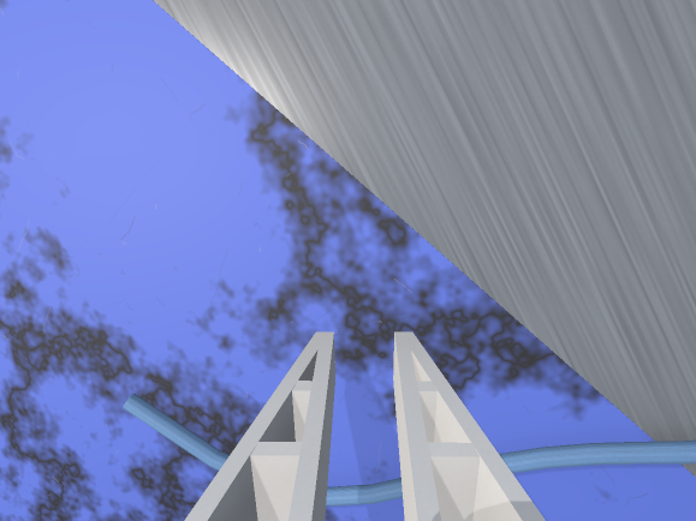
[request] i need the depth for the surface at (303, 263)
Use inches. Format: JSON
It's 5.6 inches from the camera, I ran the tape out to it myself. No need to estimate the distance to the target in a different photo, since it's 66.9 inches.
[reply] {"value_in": 5.6}
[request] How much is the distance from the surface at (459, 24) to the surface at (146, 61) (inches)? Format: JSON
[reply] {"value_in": 3.3}
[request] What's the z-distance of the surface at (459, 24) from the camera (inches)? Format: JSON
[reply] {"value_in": 4.6}
